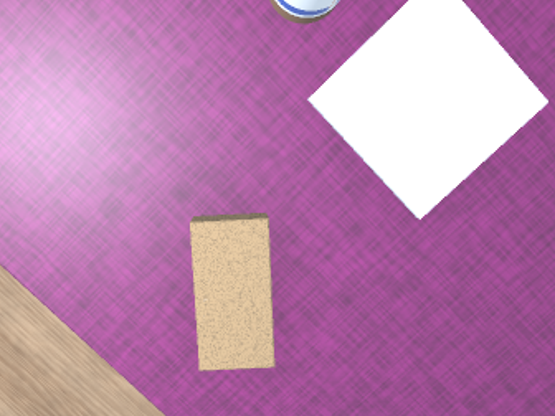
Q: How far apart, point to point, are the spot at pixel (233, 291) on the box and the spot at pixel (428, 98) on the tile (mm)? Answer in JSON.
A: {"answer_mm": 172}
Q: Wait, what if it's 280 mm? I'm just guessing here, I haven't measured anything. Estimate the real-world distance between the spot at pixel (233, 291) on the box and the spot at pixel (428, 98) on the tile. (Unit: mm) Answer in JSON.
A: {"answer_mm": 172}
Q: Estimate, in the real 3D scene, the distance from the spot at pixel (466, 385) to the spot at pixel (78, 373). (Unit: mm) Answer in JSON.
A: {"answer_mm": 948}
